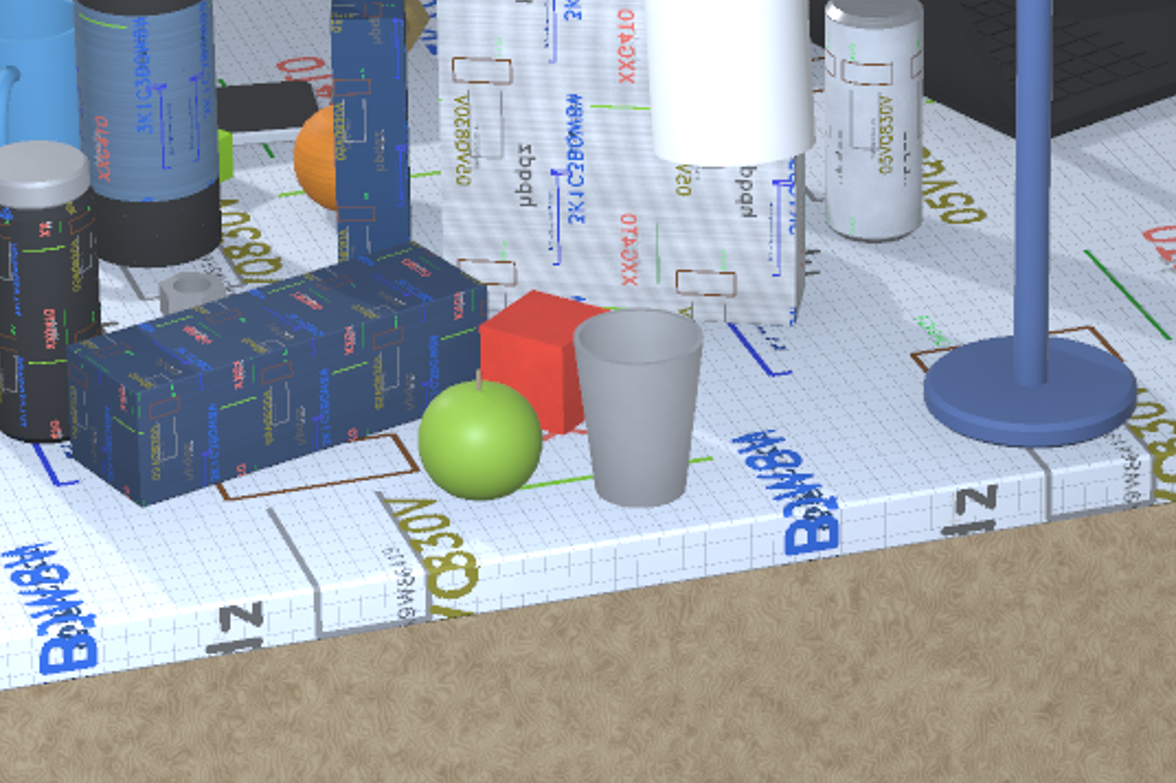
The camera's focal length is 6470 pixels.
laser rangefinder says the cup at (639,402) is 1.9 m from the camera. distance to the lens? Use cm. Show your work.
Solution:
Depth = 190.0 cm (from the question)
So the depth is 190.0 cm.
